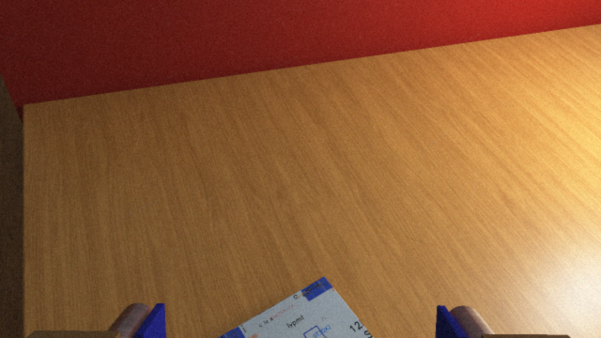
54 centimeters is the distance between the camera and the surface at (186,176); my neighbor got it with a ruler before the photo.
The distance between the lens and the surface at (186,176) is 54 centimeters.
